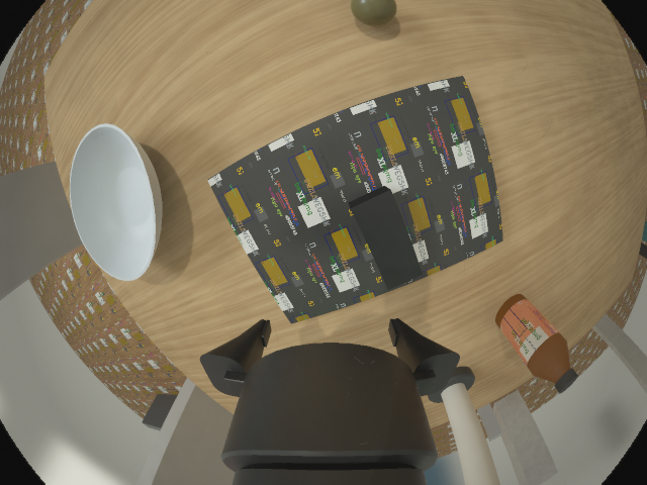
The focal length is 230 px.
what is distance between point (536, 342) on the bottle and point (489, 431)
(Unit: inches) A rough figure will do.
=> 60 inches
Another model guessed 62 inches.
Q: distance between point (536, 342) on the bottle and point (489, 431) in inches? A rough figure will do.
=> 60 inches
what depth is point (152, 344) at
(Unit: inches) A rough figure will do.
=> 48 inches
